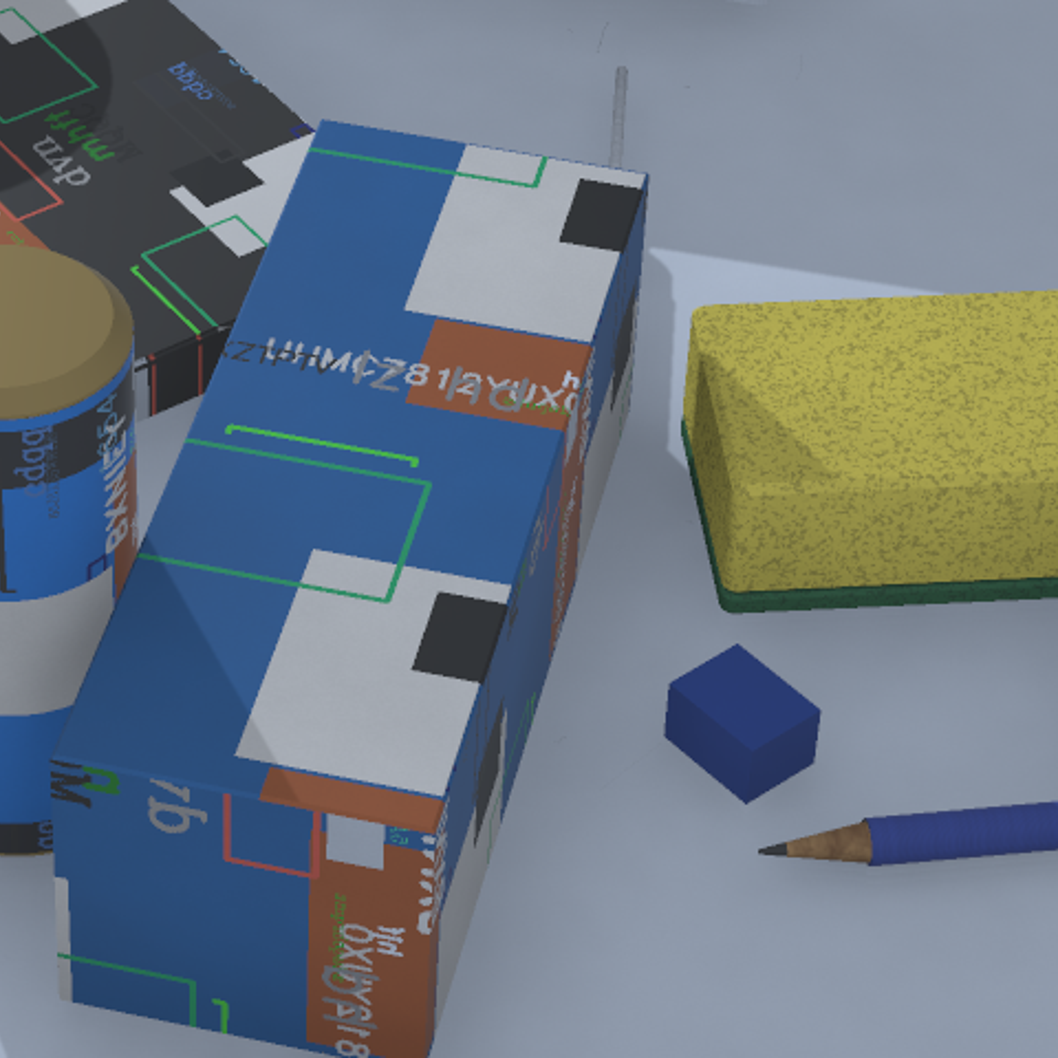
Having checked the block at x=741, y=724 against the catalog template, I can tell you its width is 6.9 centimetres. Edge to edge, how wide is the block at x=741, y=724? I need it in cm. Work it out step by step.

Physical size = 6.9 cm (as stated)
No estimate is needed, so the answer is 6.9 cm.
